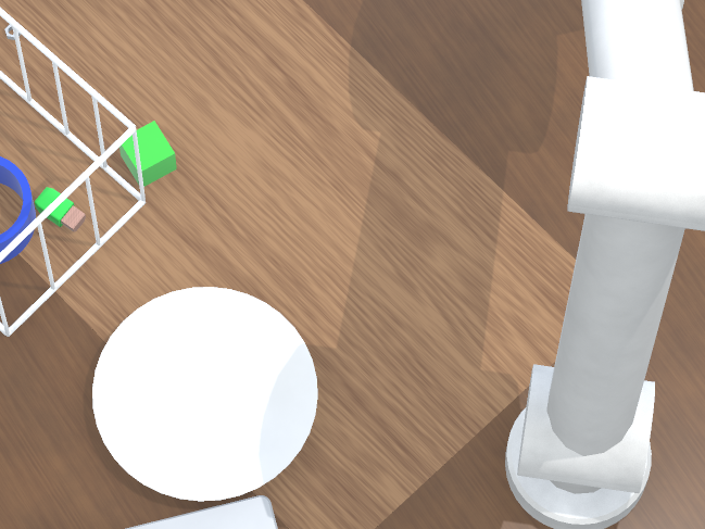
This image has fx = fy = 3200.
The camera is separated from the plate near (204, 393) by 9 feet.
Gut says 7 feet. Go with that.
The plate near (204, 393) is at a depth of 9 feet.
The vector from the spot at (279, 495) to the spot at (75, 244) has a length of 1 foot.
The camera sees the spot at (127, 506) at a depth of 9 feet.
